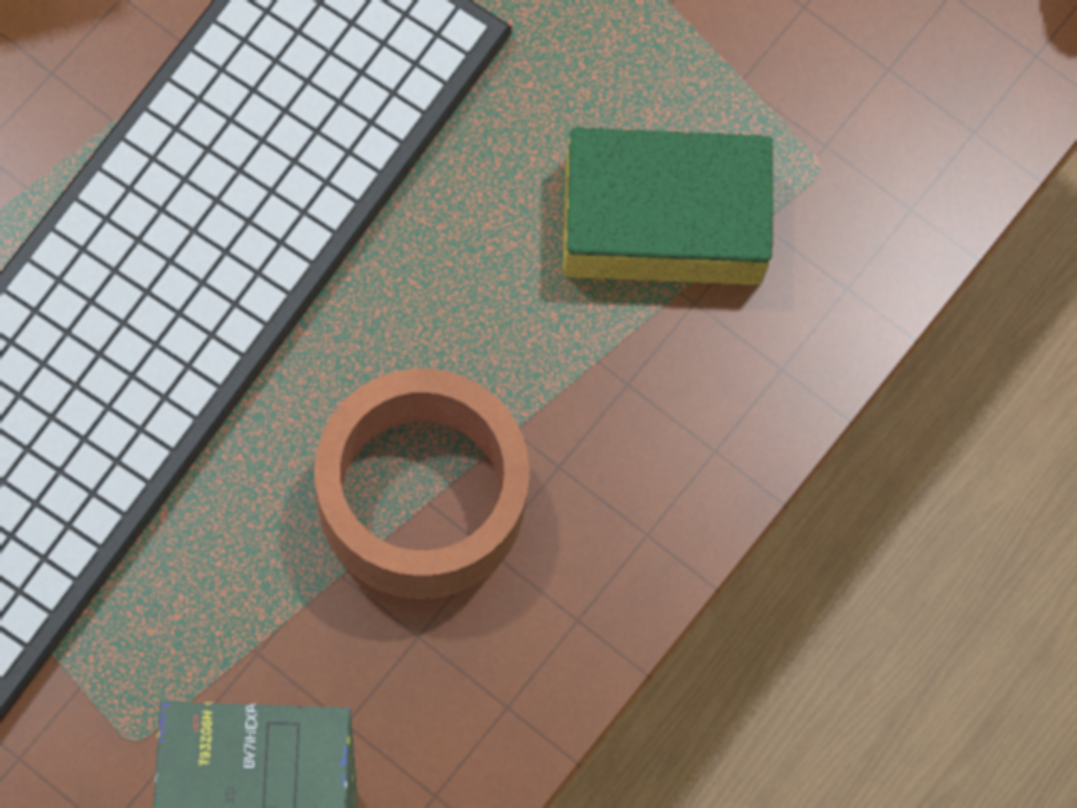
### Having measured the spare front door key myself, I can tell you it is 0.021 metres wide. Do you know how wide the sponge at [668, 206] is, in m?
0.1

